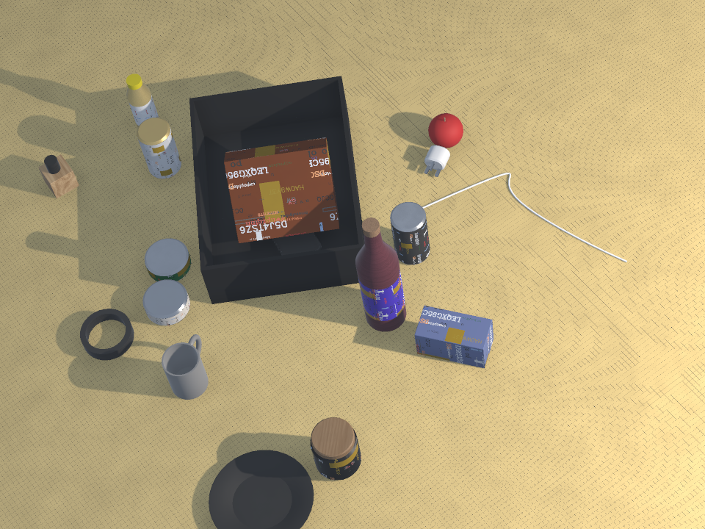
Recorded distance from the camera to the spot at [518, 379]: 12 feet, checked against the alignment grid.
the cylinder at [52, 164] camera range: 13 feet
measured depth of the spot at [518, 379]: 12 feet
